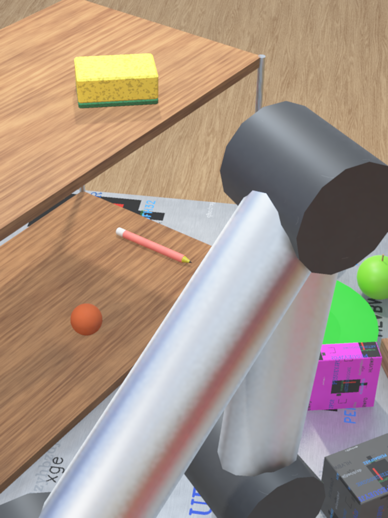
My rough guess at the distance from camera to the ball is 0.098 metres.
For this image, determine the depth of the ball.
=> 1.236 metres.
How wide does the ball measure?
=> 0.039 metres.
